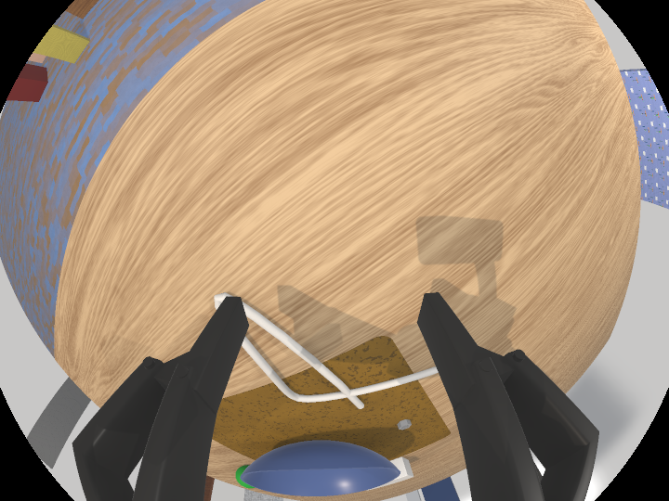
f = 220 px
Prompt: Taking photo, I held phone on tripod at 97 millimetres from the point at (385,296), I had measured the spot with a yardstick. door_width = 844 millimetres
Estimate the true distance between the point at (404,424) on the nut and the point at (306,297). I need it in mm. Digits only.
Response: 144

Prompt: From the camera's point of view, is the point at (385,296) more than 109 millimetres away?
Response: no

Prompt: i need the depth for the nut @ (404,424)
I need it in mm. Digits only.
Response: 136

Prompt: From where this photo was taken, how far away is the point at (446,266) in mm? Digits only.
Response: 95

